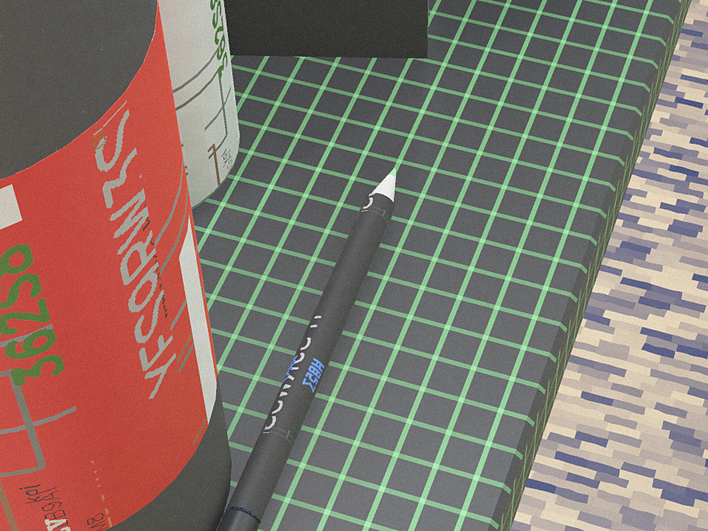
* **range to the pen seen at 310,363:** 0.425 metres
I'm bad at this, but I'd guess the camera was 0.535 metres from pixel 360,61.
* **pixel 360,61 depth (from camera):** 0.508 metres
